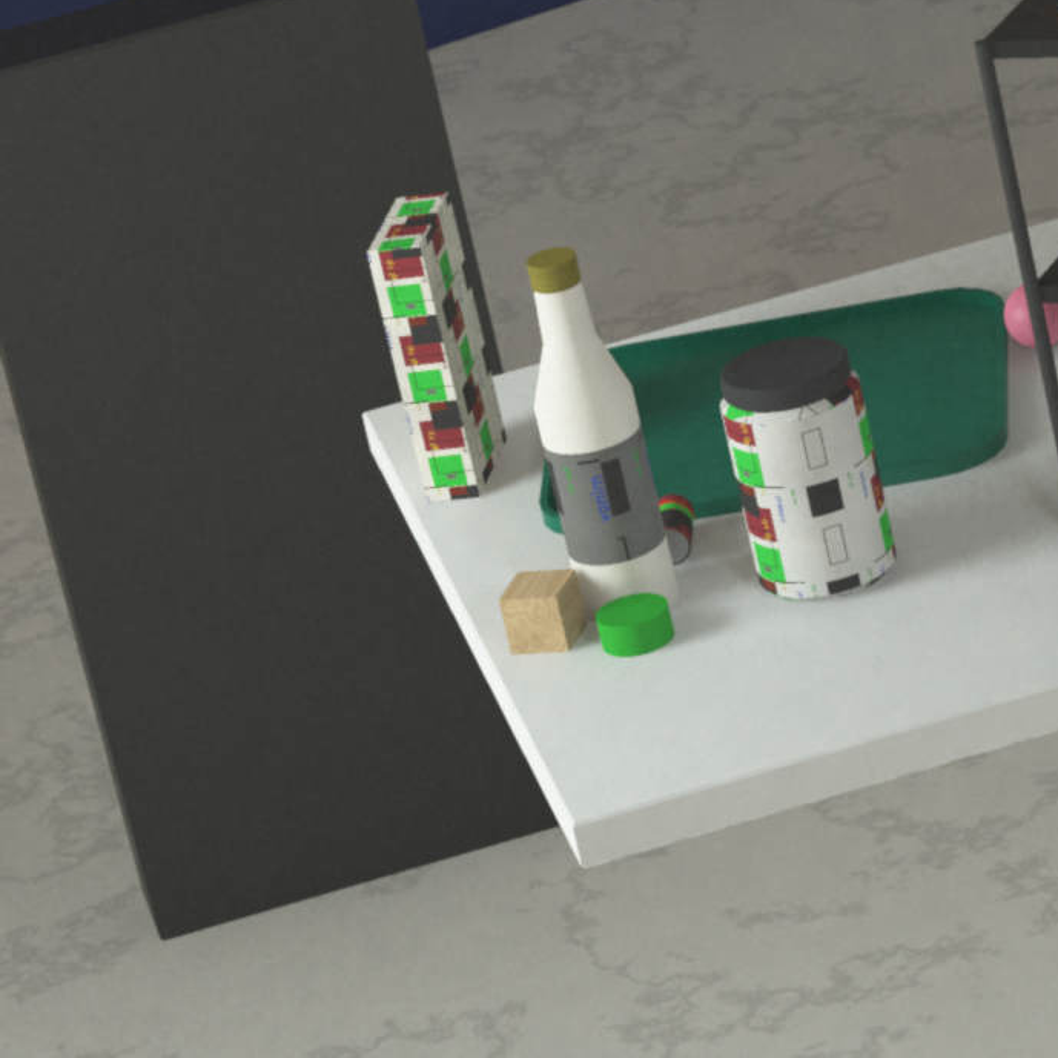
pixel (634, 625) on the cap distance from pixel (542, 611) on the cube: 0.06m
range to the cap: 4.38m
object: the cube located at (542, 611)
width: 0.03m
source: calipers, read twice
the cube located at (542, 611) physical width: 0.03m
